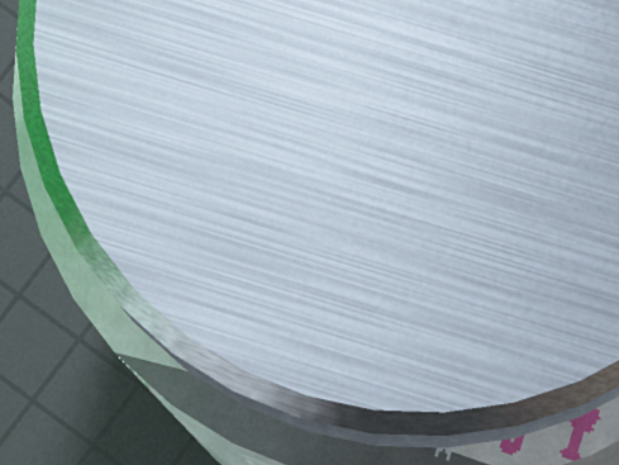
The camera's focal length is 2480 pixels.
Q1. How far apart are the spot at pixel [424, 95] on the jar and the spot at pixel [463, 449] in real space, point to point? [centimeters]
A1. 3.6

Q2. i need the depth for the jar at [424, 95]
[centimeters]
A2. 23.5

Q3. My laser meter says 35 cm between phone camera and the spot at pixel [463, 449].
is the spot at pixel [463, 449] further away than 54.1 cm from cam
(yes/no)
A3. no

